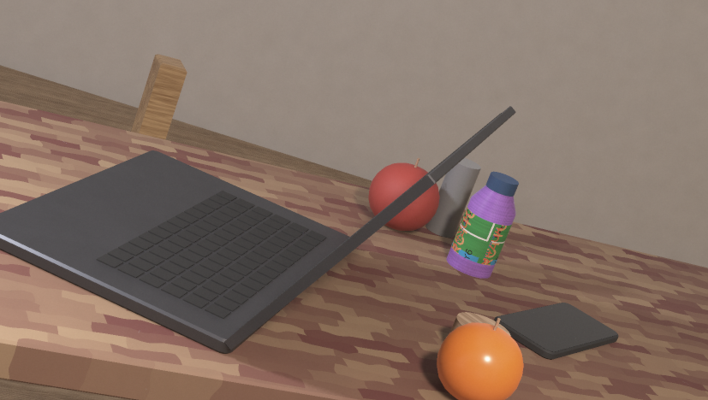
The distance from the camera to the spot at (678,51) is 4.524 metres.
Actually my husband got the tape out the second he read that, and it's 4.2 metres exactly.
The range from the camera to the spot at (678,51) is 4.2 metres.
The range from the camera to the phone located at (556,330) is 1.182 metres.
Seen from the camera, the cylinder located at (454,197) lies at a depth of 1.327 metres.
